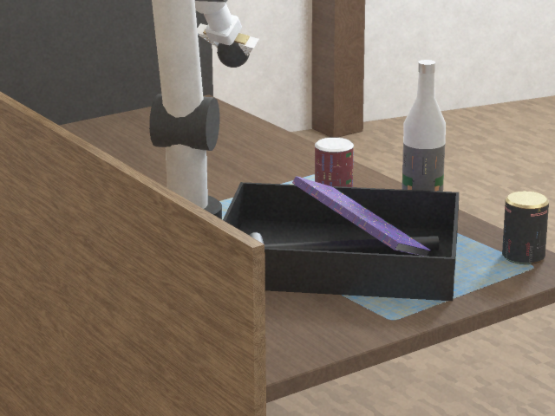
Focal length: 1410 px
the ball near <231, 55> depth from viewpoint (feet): 9
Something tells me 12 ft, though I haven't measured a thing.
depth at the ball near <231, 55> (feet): 9
